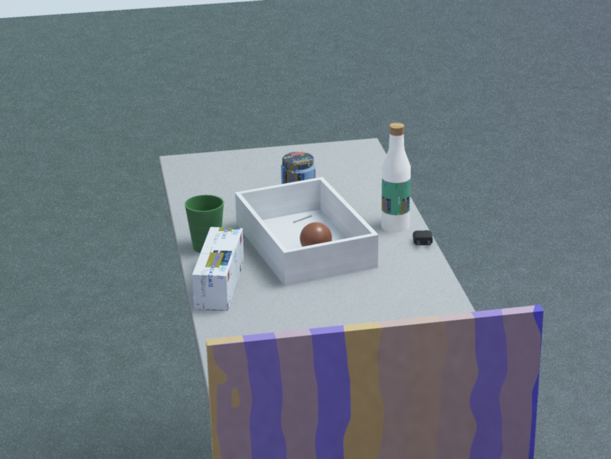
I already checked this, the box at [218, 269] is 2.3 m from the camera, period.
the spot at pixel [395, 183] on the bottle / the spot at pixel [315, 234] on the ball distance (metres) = 0.2
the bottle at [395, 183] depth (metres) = 2.5
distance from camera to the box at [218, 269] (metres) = 2.3
